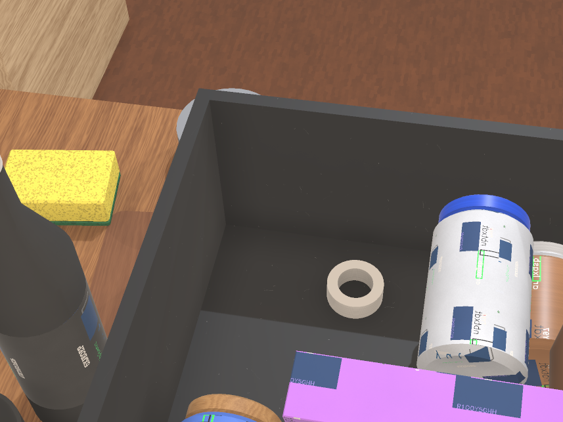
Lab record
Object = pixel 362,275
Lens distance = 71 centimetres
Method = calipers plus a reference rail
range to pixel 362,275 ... 71 centimetres
